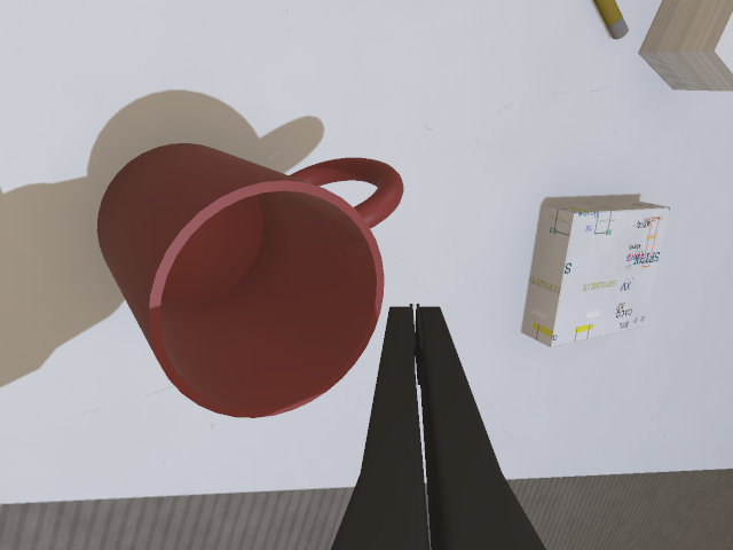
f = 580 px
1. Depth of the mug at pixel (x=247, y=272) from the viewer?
Looks like 28.4 centimeters.
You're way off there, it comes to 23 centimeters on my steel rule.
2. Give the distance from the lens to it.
It's 23 centimeters away.
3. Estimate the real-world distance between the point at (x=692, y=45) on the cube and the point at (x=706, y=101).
It comes to 8.3 centimeters.
